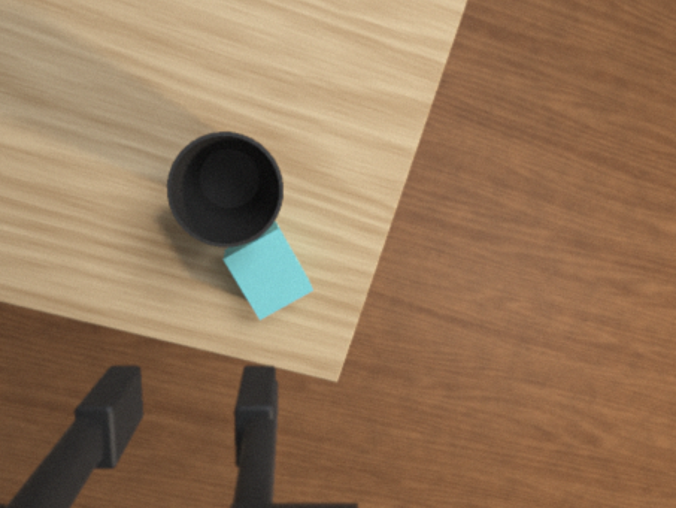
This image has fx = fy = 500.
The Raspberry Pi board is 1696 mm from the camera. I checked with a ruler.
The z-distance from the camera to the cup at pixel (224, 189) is 455 mm.
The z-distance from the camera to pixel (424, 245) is 1389 mm.
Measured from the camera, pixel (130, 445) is 1374 mm away.
